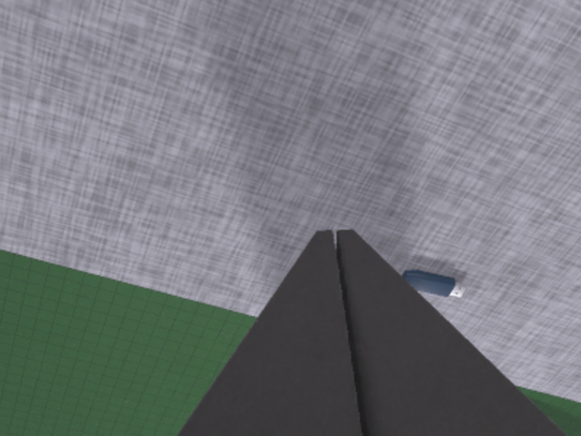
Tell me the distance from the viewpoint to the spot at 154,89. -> 220 millimeters.
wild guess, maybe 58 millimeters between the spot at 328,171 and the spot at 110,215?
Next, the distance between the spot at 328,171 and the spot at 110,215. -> 99 millimeters.
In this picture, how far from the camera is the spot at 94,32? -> 205 millimeters.
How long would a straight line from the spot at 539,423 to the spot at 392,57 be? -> 161 millimeters.
